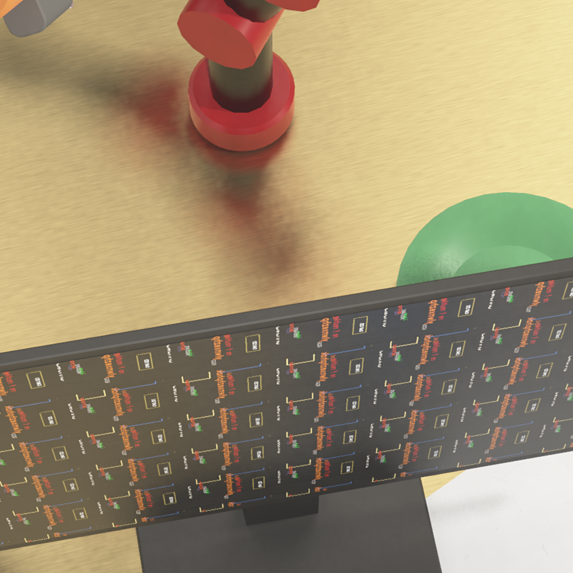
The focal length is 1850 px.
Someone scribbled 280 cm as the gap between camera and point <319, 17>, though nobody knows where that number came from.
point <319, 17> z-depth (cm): 159.7
